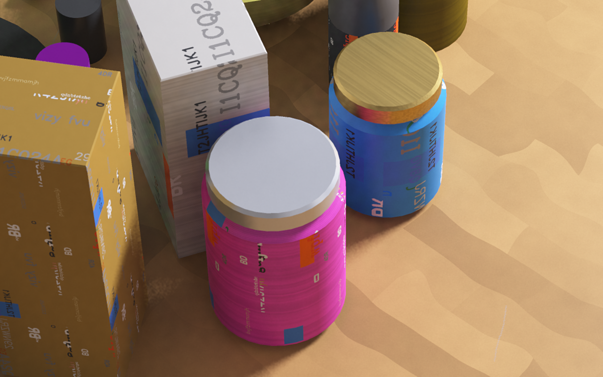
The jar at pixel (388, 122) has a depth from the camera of 117.6 centimeters.
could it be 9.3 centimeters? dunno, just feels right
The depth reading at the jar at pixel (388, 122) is 117.6 centimeters.
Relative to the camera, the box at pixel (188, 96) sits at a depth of 112.3 centimeters.
